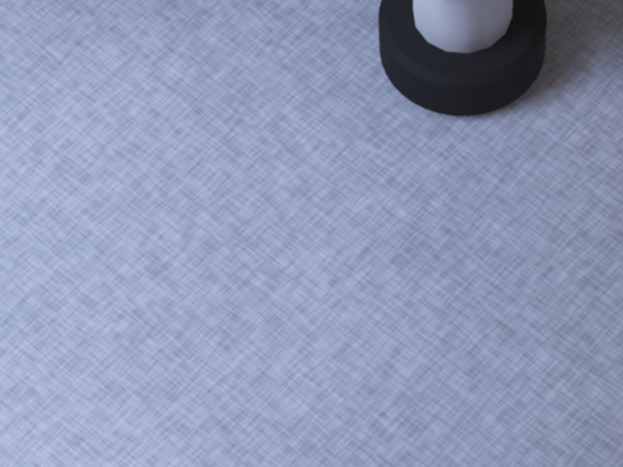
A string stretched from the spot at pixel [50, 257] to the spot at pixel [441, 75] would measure 0.2m.
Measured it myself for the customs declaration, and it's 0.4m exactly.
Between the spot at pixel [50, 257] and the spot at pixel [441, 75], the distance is 0.4m.
